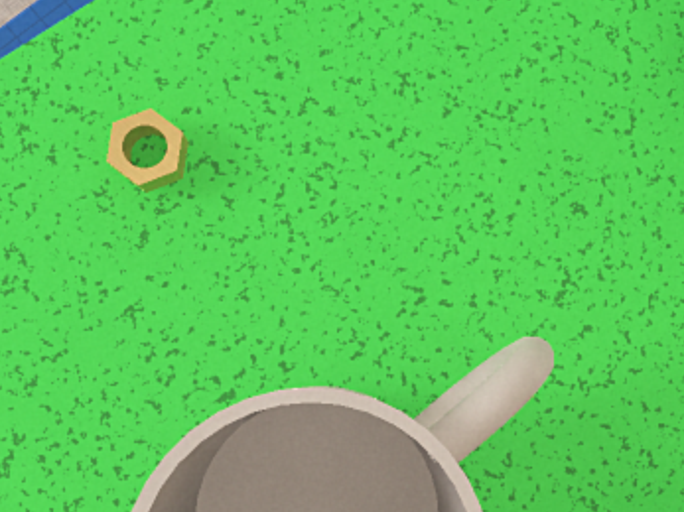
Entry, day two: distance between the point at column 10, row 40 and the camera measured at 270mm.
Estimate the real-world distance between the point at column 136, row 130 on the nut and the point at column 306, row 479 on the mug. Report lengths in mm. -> ~110mm.
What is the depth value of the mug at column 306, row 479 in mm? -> ~246mm.
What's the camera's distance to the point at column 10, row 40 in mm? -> 270mm.
